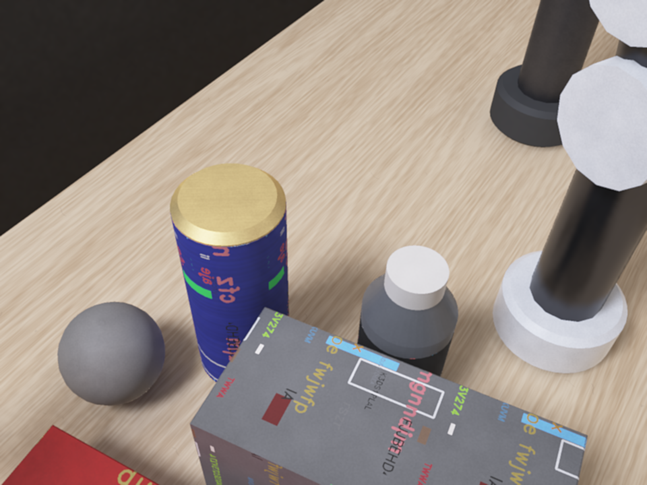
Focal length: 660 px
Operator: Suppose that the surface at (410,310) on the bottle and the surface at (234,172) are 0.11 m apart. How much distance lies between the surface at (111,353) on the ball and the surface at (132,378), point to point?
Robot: about 0.018 m
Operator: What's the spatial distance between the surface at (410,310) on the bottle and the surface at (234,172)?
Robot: 0.11 m
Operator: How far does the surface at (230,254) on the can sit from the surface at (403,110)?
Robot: about 0.329 m
